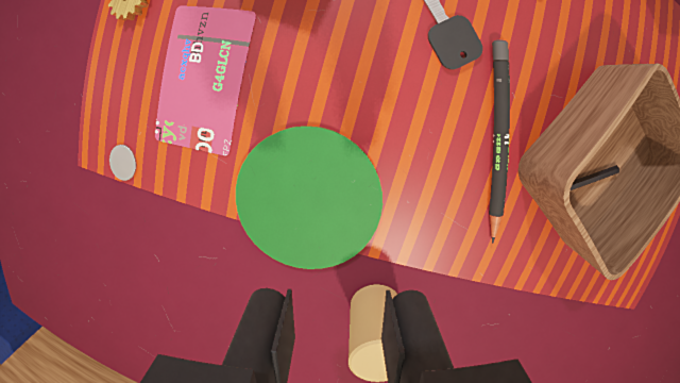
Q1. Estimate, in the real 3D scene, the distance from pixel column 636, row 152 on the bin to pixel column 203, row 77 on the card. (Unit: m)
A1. around 0.299 metres

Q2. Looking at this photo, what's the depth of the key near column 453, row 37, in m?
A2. around 0.156 metres

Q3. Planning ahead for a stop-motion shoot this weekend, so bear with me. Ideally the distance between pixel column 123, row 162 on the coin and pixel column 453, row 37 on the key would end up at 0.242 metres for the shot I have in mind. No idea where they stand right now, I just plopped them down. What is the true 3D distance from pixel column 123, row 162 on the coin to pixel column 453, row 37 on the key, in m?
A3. around 0.22 metres

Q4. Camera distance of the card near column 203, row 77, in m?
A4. around 0.171 metres

